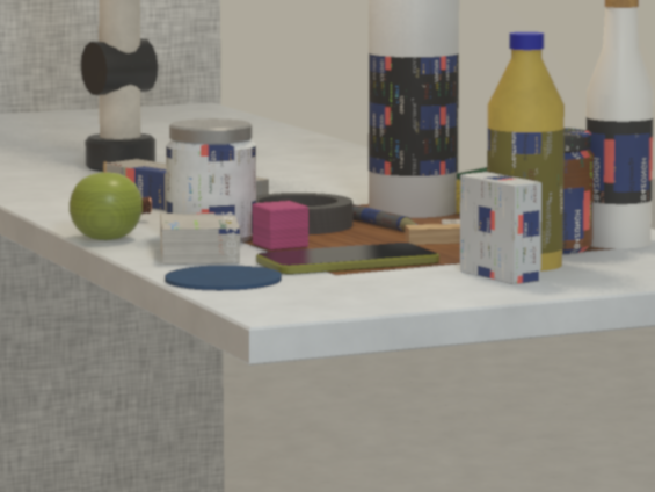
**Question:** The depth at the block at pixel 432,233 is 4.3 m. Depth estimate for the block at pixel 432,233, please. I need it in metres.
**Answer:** 4.3 metres

